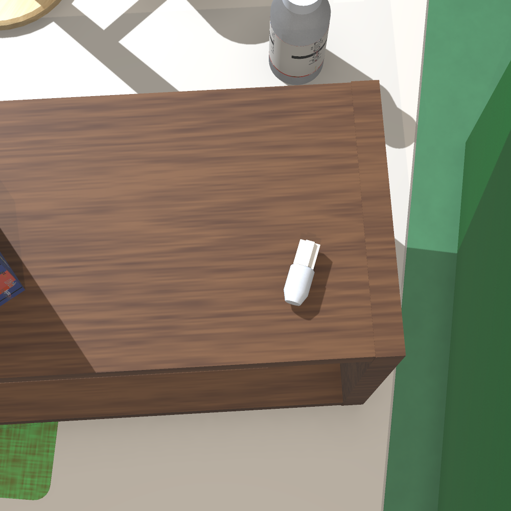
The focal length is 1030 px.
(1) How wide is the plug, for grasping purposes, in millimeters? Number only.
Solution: 14
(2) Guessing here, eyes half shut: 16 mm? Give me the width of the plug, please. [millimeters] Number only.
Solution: 14
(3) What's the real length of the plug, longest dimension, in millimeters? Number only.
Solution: 37
